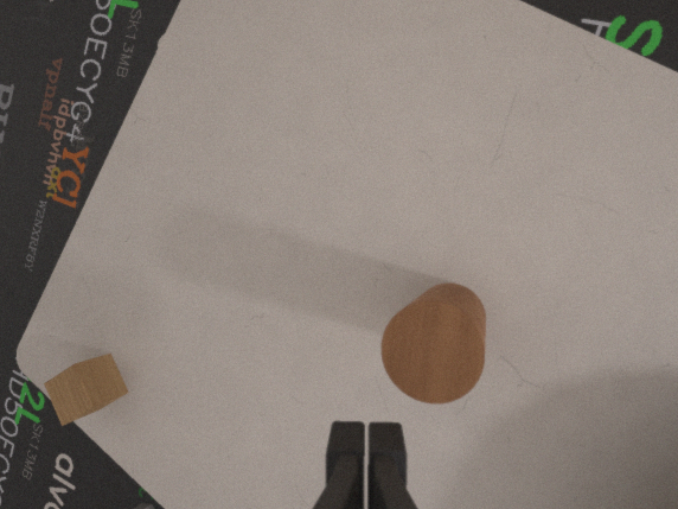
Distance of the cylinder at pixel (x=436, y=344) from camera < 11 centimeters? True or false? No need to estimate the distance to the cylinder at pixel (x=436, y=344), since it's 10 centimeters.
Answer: true
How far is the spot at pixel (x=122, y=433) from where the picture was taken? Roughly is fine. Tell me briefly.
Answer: 19 centimeters from the camera.
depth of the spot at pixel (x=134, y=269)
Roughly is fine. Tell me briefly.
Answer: 19 centimeters.
